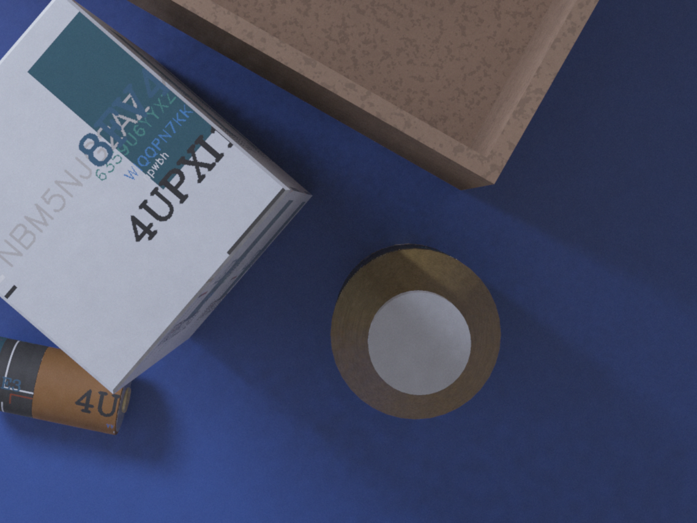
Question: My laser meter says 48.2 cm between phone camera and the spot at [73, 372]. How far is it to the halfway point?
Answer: 24.1 cm.

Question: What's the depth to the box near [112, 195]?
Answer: About 34.6 cm.

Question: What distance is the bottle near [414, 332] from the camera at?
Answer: About 40 cm.

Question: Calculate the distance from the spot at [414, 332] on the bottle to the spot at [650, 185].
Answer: About 12.4 cm.

